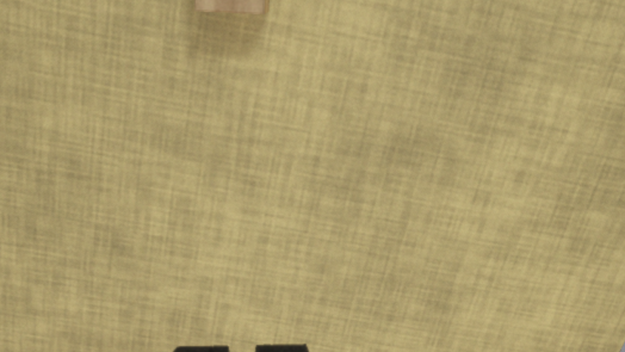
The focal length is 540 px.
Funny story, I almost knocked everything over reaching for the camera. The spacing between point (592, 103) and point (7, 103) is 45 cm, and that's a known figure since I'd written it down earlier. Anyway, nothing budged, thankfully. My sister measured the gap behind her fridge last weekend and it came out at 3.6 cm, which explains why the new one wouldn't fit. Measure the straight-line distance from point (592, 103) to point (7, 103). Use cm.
It's 45 cm, as stated.
